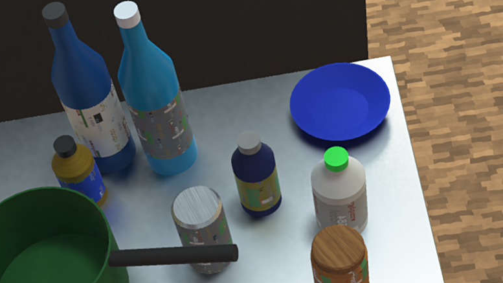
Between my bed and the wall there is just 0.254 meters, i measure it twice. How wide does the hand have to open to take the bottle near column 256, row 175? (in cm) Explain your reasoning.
Distance ≈ 132.2 cm
Edges: (235, 178), (276, 168)
Apparent size = √((276 - 235)² + (178 - 168)²) = 42 px
Focal length ≈ 1000 px
Physical size = distance · apparent size / focal length = 132.2 · 42 / 1000 = 5.6 cm
